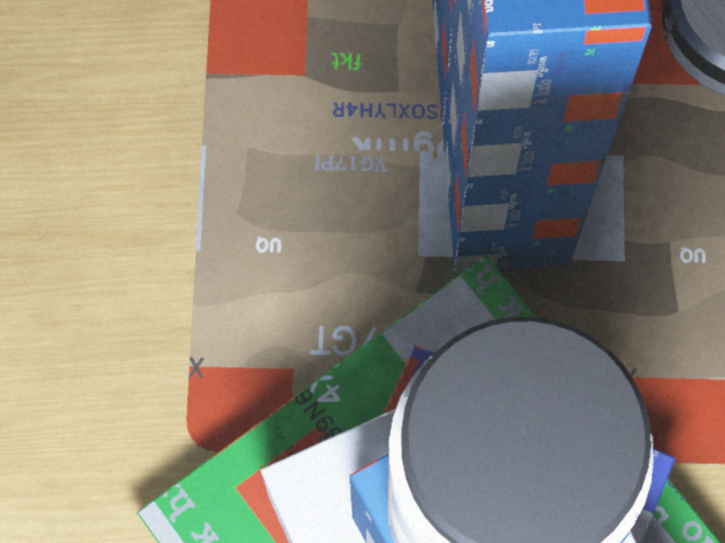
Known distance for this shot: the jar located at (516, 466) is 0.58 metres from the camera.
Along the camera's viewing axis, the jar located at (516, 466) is 0.58 metres out.
